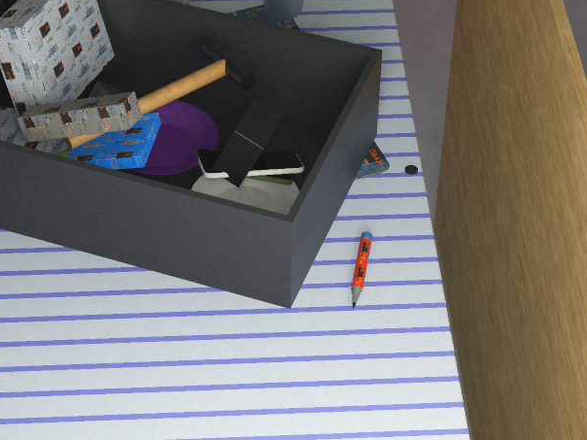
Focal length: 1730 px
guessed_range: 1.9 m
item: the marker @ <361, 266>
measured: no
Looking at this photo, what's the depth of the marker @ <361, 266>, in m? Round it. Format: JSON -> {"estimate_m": 2.5}
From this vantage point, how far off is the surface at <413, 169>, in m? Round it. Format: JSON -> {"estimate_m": 2.7}
